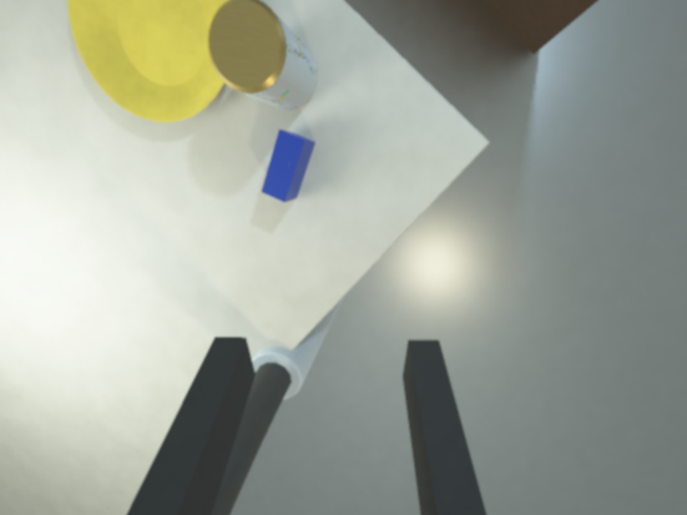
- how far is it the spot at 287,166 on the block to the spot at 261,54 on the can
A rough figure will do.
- ~5in
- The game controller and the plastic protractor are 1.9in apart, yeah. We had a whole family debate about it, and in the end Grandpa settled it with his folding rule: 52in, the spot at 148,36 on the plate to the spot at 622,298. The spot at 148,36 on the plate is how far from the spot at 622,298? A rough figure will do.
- 52in
